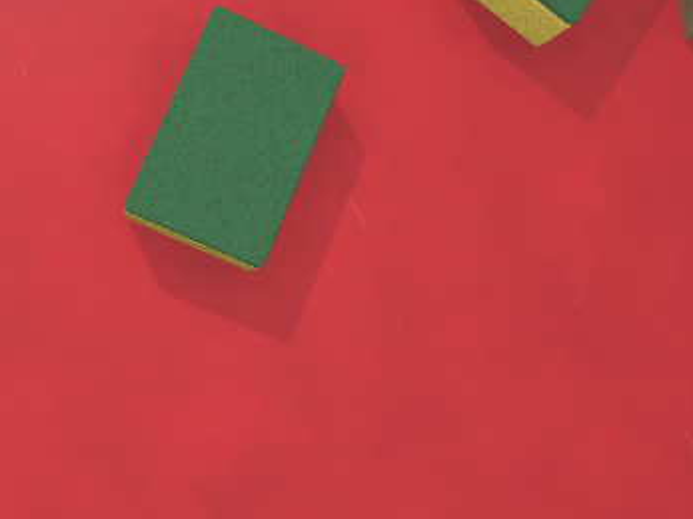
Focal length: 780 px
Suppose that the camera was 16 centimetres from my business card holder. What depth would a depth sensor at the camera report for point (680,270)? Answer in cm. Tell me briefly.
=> Seen from the camera, point (680,270) lies at a depth of 46.7 cm.
